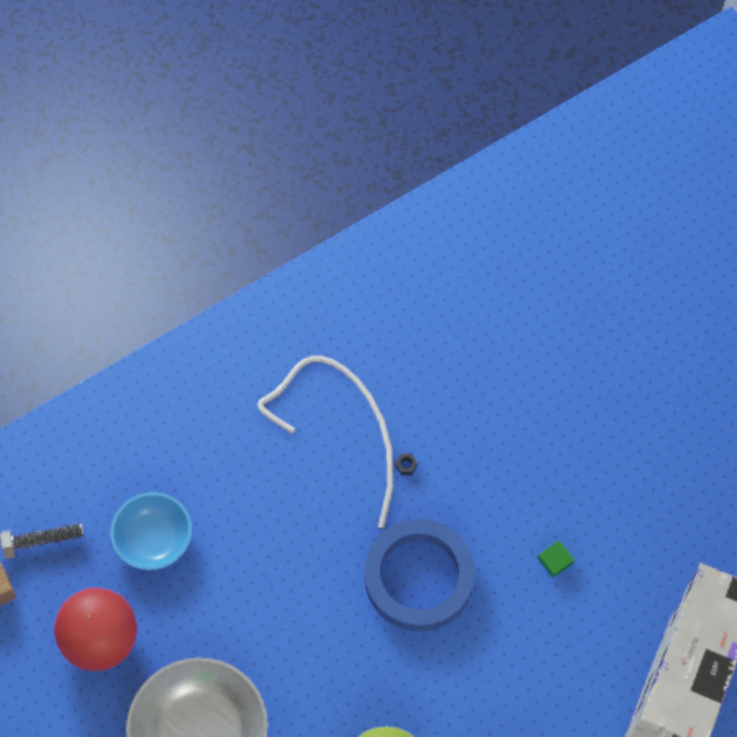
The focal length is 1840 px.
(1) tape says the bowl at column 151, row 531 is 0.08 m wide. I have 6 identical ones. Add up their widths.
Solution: 0.48 m
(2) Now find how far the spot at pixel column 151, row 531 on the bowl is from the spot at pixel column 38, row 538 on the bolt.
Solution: 0.11 m
